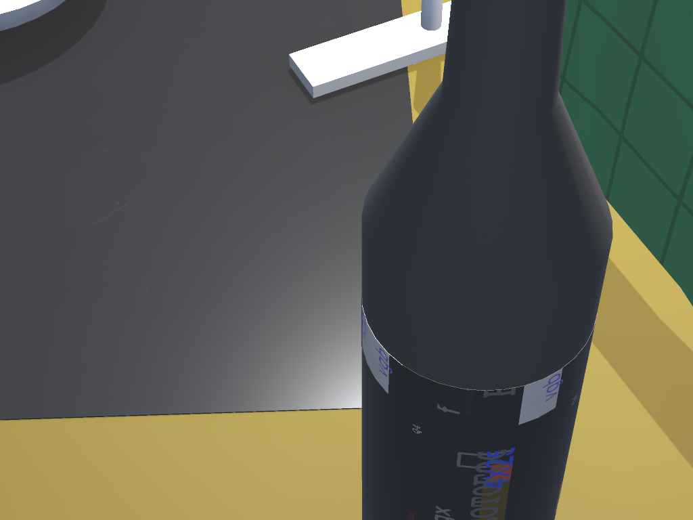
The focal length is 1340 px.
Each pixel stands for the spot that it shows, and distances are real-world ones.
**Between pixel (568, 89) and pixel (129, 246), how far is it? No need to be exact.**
~22 cm

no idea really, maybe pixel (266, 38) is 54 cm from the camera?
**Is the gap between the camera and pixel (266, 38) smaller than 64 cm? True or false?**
false

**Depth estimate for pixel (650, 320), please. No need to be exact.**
~62 cm

